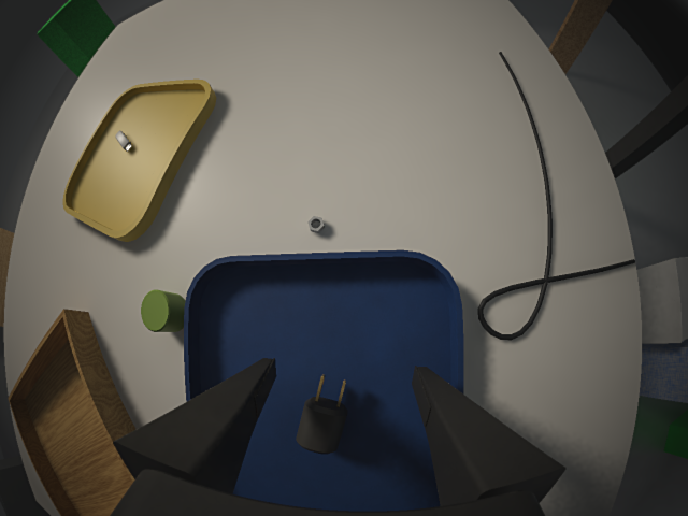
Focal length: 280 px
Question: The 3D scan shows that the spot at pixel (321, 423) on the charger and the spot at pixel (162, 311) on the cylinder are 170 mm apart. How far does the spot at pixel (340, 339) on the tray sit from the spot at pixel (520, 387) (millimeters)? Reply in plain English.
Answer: I get 182 mm.

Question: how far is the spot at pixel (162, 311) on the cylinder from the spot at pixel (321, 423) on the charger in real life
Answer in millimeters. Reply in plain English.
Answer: 170 mm

